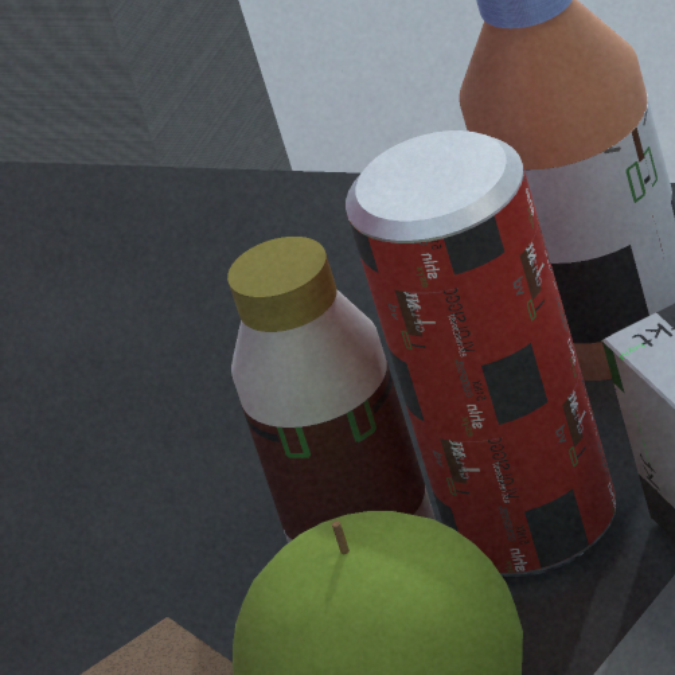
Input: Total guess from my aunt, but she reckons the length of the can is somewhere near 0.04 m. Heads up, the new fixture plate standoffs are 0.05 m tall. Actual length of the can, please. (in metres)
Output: 0.14
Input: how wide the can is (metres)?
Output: 0.05
